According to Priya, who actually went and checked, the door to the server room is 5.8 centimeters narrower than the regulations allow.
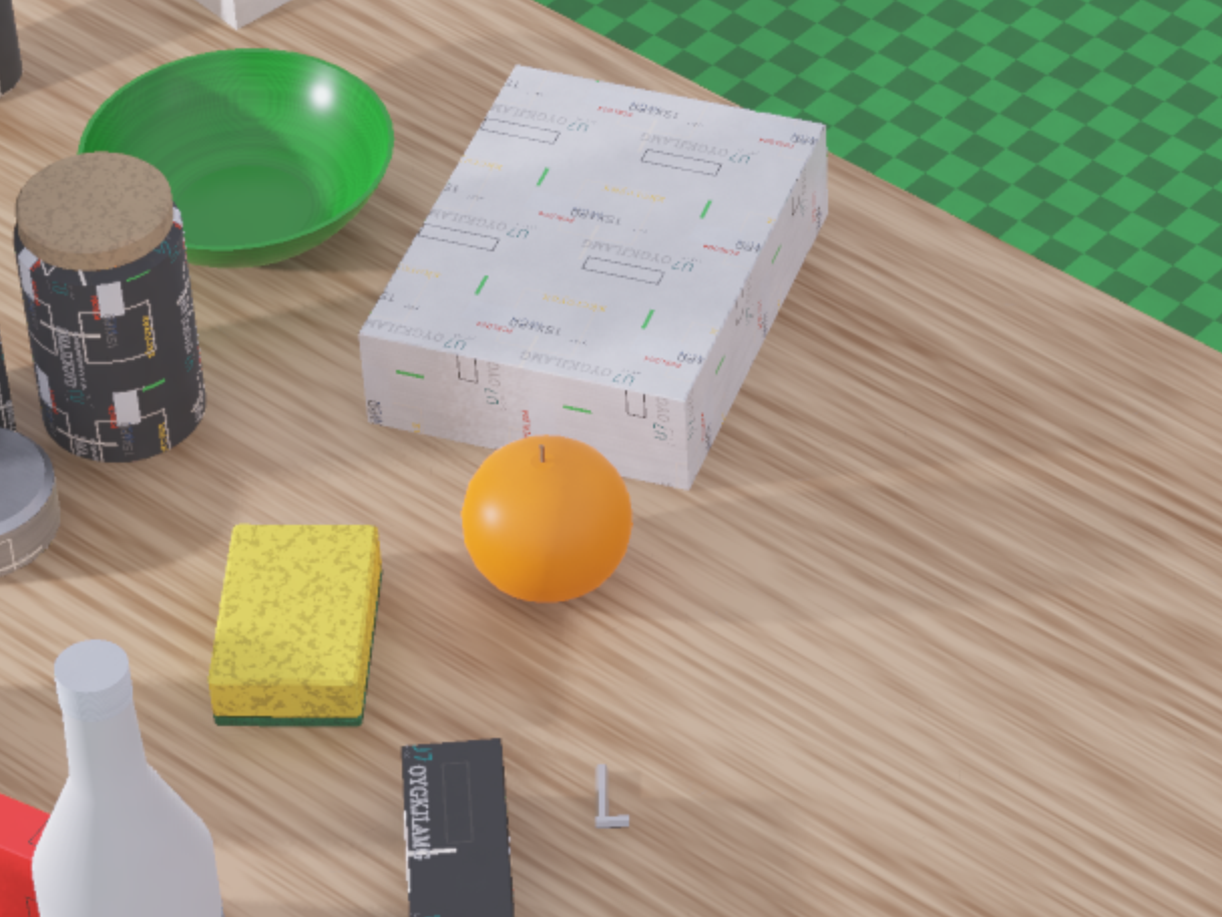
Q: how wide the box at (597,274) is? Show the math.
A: Depth ≈ 264.4 cm
Edges: (416, 235), (776, 311)
Apparent size = sqrt((776 - 416)^2 + (311 - 235)^2) = 368 px
Focal length ≈ 5160 px
Real size = depth * apparent size / focal length = 264.4 * 368 / 5160 = 18.9 cm
